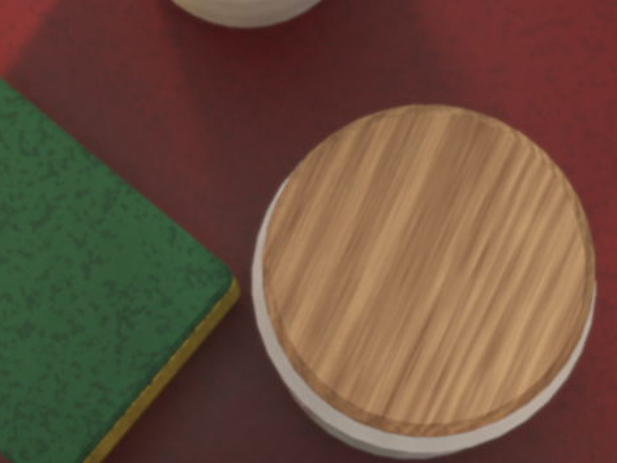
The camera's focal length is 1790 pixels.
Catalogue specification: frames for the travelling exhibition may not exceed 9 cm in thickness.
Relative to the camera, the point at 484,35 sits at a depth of 41 cm.
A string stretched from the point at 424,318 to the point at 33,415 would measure 10 cm.
